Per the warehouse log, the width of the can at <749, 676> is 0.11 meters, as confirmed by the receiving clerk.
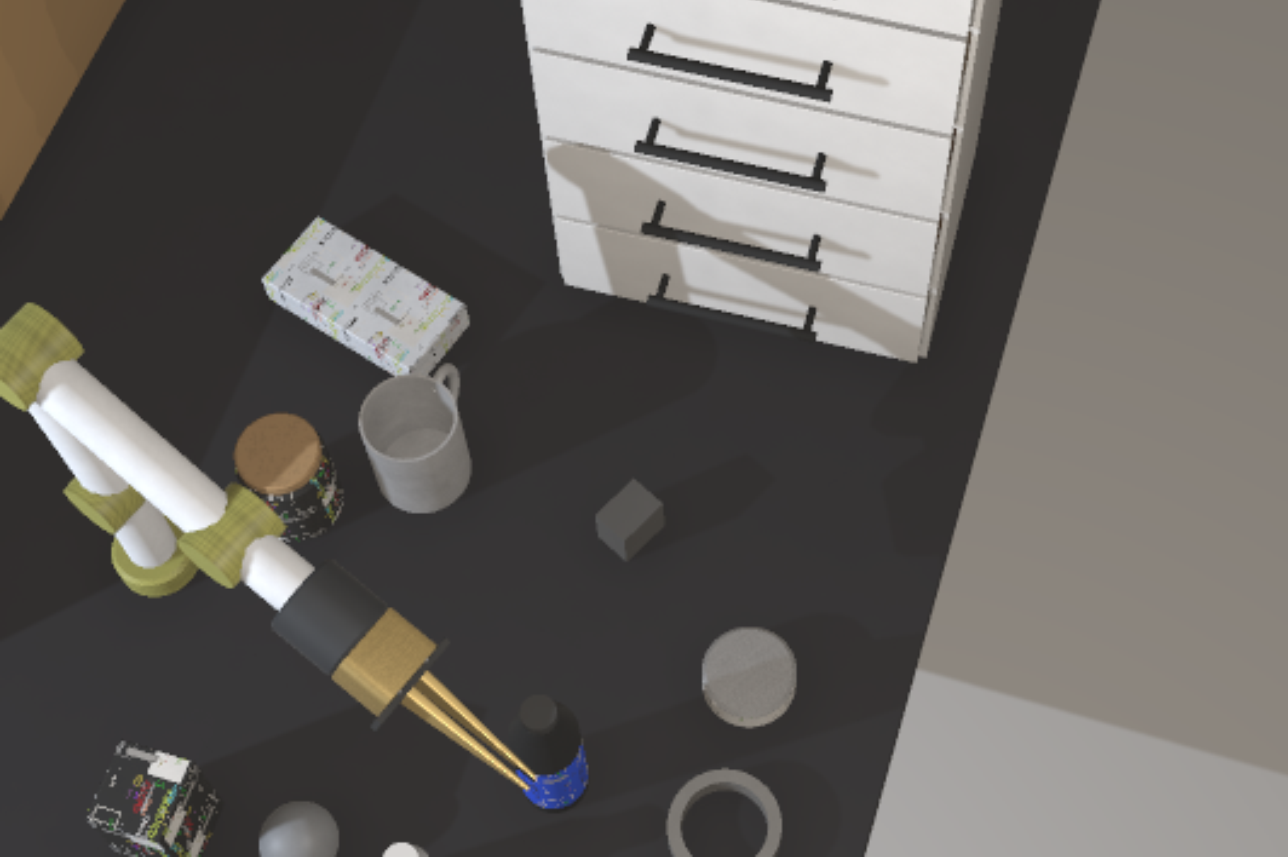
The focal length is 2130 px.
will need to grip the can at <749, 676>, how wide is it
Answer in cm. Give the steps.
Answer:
Physical size = 11.0 cm (from the question)
No estimate is needed, so the answer is 11.0 cm.
